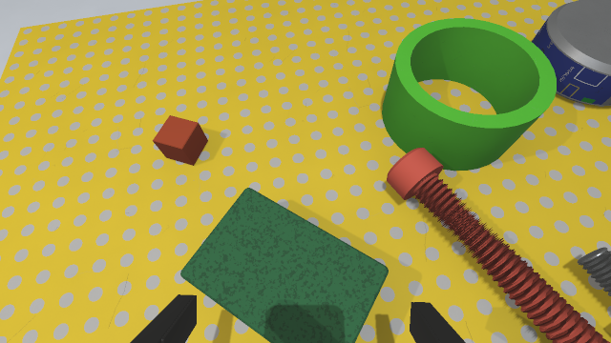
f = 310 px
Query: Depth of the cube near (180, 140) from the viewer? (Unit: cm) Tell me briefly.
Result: Around 20.5 centimetres.
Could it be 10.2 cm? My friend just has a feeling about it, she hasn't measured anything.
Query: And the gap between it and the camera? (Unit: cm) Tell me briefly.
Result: About 20.5 centimetres.
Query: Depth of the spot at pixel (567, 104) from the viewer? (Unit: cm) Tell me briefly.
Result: Estimated at 23.6 centimetres.
